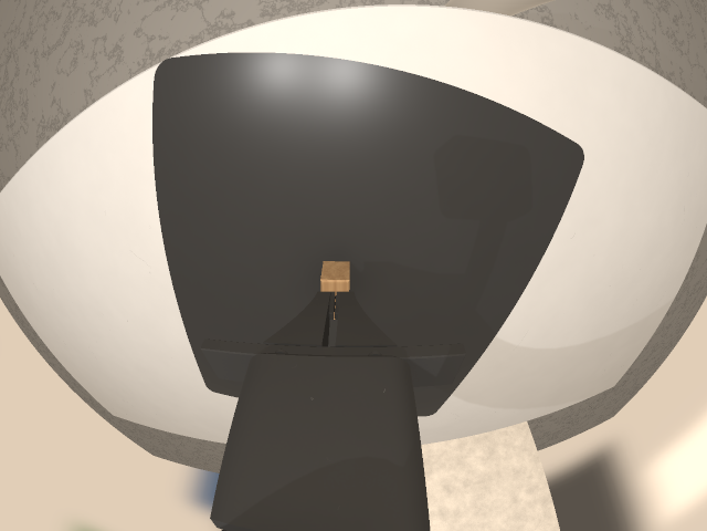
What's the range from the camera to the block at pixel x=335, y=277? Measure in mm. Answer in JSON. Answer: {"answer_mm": 205}
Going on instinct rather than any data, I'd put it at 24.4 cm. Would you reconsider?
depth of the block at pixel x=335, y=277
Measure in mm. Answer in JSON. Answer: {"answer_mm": 205}
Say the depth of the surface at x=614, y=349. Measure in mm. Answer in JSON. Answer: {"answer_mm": 332}
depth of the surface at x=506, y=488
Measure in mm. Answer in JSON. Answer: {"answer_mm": 779}
